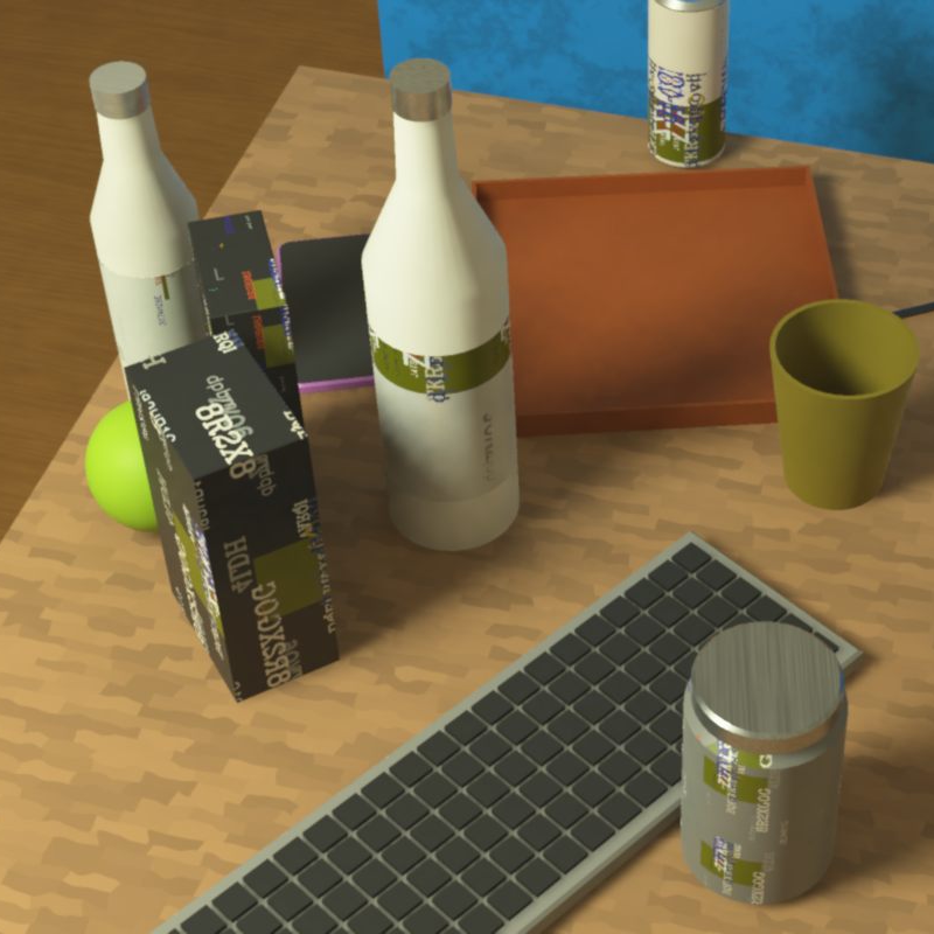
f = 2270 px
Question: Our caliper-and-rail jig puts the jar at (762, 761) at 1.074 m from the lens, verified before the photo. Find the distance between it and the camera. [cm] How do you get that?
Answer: Depth = 107.4 cm (your figure)
There's nothing to calculate: the depth is 107.4 cm.
